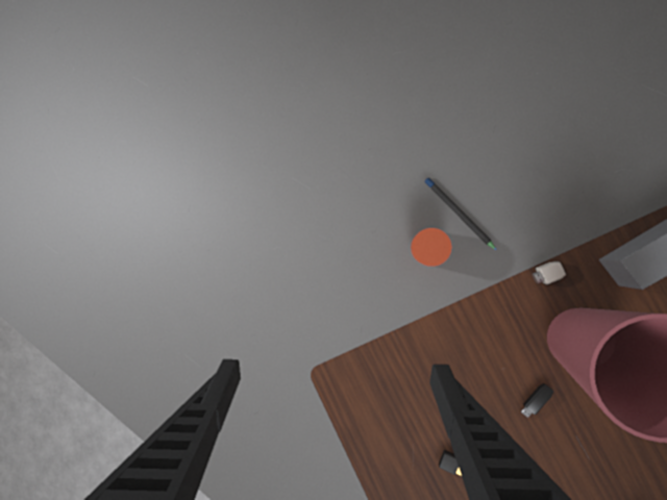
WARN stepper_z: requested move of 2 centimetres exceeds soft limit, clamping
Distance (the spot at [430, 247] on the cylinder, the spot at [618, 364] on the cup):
21 centimetres
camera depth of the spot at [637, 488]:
34 centimetres
